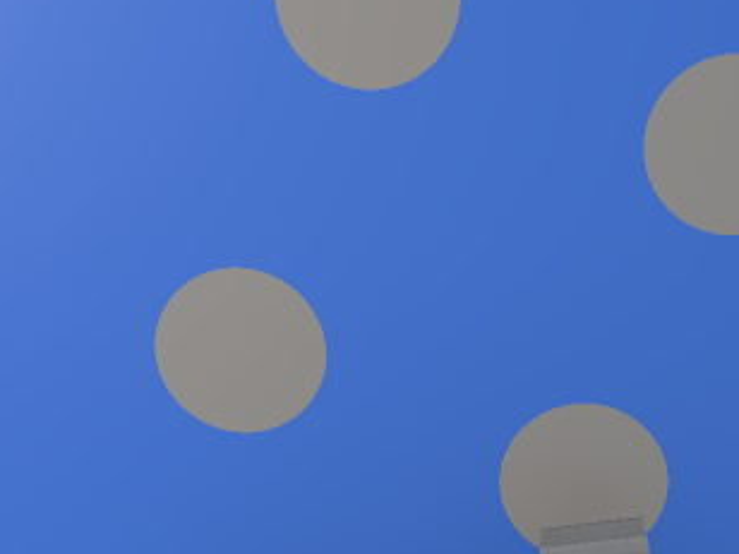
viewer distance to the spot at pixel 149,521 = 13.8cm
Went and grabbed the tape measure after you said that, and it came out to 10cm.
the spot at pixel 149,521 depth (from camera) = 10cm
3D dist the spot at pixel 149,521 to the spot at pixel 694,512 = 4.6cm
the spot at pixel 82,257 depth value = 9.5cm
